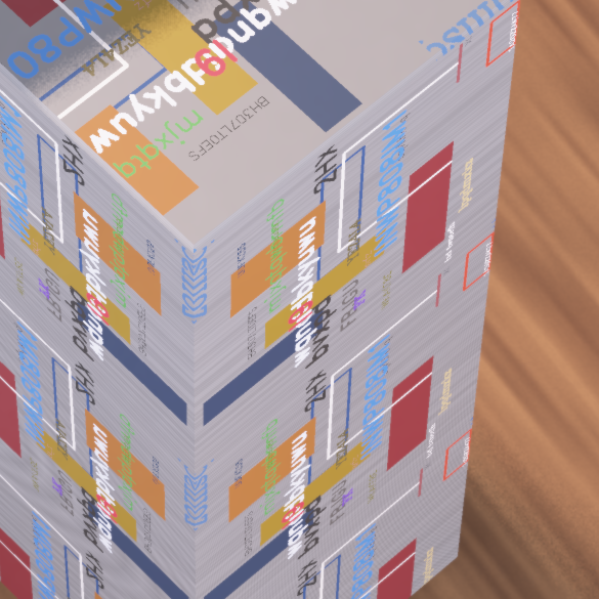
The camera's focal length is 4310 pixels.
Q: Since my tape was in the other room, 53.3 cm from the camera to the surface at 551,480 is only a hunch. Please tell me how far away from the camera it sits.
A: The camera is 88.8 cm from the surface at 551,480.
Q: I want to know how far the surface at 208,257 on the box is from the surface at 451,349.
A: Approximately 12 cm.
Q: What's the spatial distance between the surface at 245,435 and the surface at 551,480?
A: My estimate is 15.6 cm.
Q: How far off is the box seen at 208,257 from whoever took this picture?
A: Approximately 68.1 cm.
